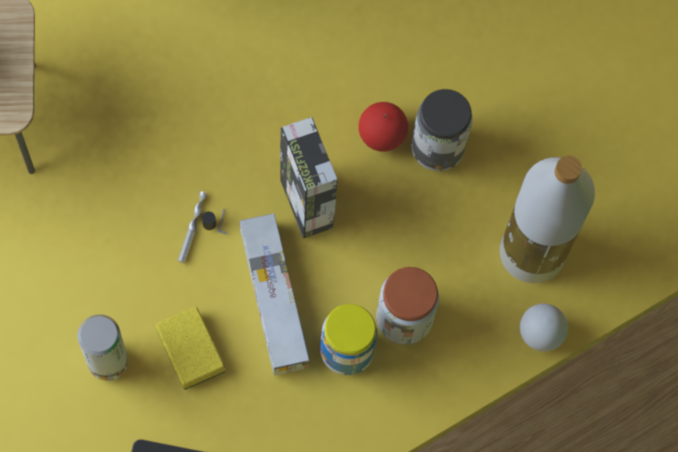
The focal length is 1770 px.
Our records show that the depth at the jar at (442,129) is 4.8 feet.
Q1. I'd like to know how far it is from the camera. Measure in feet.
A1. 4.8 feet.

